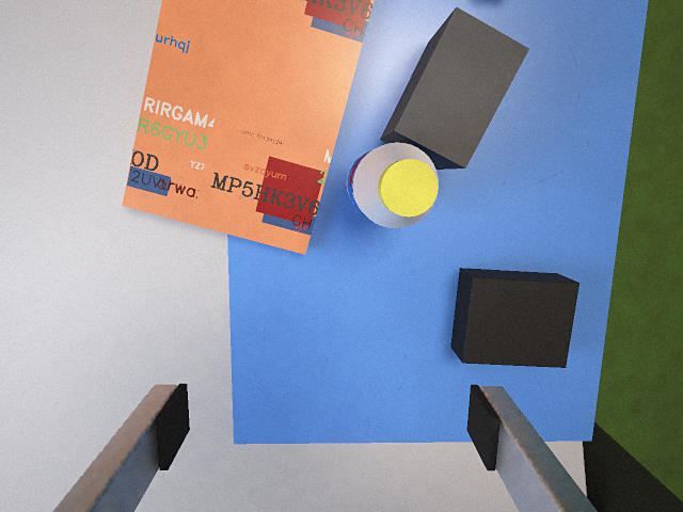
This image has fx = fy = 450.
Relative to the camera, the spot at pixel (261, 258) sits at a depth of 376 mm.
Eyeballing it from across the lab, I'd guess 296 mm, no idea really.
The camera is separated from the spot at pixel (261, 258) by 376 mm.
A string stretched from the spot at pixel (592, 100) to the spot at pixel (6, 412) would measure 565 mm.
